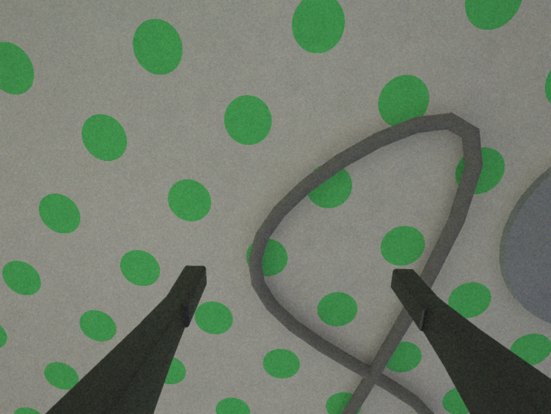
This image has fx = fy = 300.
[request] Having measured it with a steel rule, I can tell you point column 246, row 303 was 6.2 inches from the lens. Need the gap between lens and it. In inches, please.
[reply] 6.2 inches
